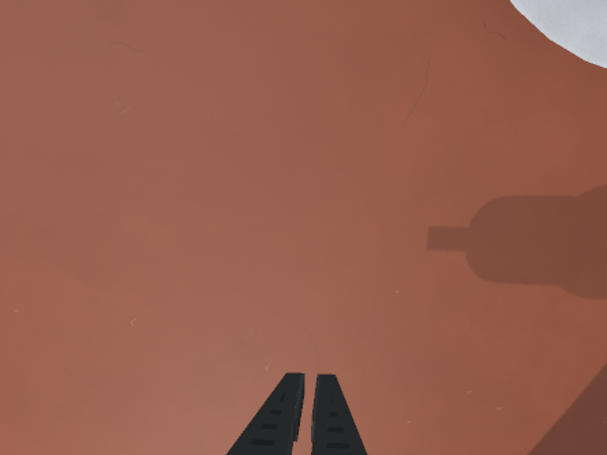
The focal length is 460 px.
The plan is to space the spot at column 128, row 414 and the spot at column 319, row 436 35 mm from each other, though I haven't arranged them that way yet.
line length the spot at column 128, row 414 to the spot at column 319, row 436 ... 229 mm
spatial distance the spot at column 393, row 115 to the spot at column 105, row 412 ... 251 mm
